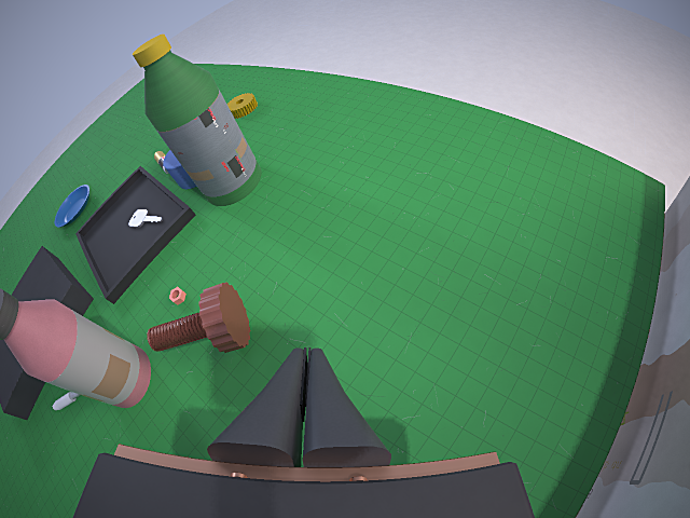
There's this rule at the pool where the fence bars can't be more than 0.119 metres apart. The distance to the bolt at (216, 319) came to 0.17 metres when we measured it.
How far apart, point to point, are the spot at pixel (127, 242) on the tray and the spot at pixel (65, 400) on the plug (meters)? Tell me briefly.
Straight line: 0.153 metres.
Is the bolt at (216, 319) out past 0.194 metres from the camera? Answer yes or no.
No.
